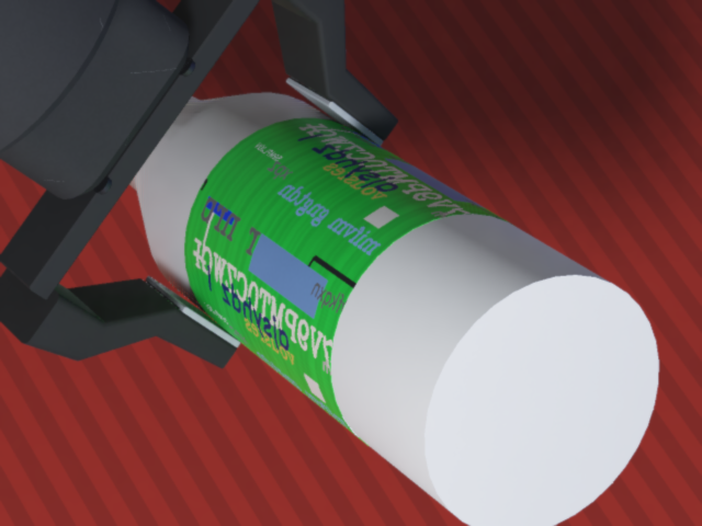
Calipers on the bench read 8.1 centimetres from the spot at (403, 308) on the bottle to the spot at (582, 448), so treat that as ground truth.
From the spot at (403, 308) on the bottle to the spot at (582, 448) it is 8.1 centimetres.
